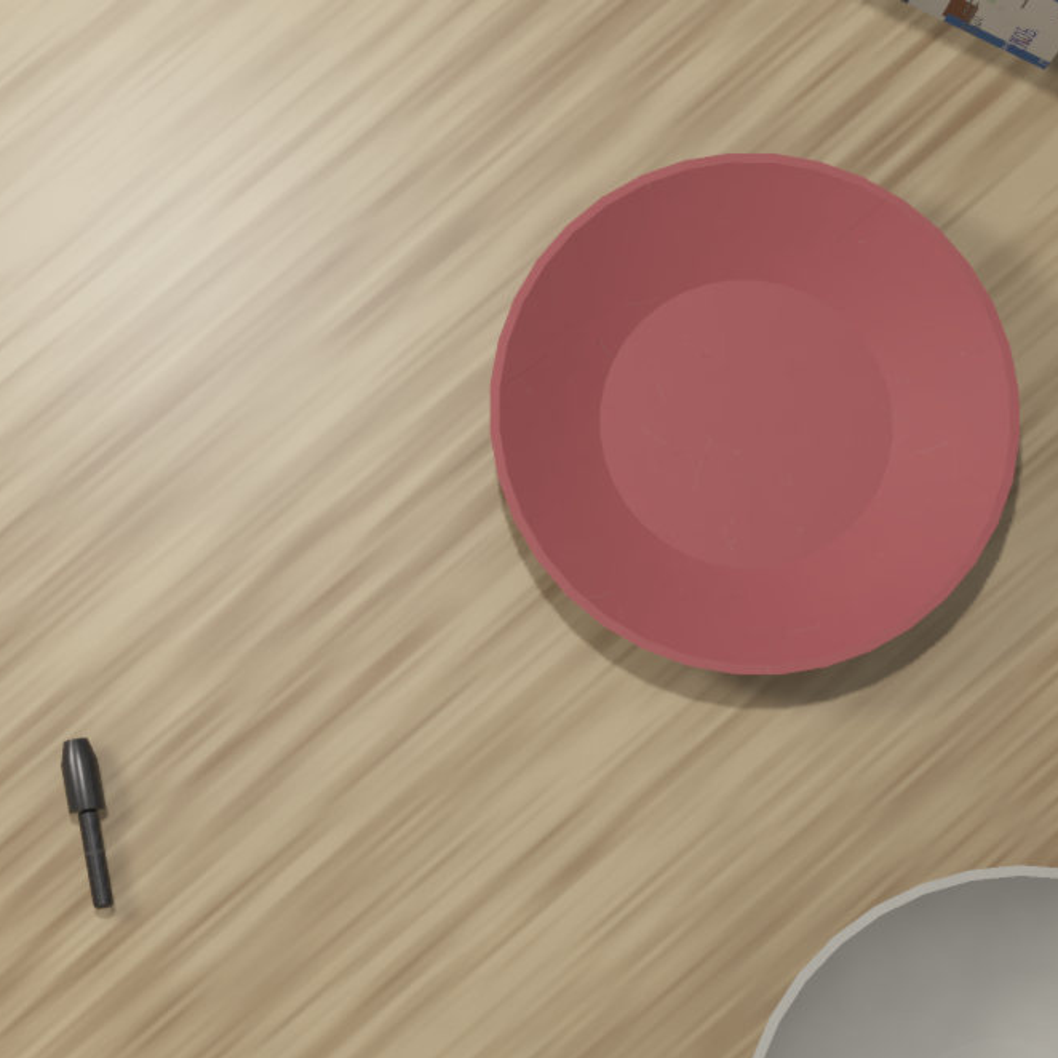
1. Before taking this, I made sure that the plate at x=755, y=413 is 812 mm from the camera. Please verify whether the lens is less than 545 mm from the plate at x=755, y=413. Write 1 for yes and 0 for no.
0
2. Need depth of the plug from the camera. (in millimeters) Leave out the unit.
794
